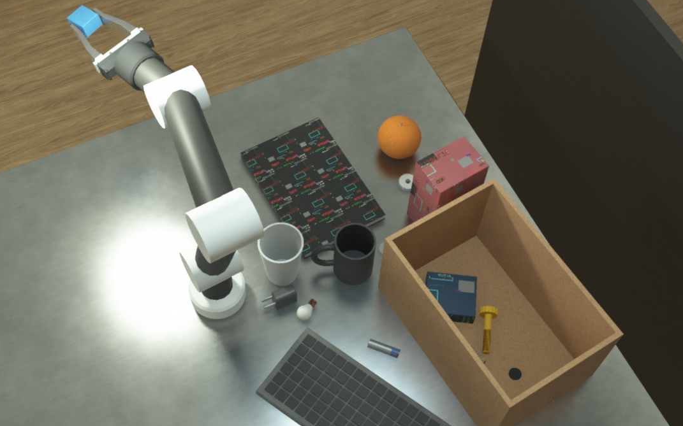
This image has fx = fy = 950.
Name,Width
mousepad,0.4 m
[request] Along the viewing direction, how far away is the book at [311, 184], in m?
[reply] approximately 1.6 m
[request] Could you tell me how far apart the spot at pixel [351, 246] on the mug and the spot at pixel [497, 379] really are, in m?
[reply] approximately 0.3 m
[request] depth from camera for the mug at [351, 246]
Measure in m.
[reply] approximately 1.5 m
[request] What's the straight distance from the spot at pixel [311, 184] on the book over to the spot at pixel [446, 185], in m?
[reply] approximately 0.3 m
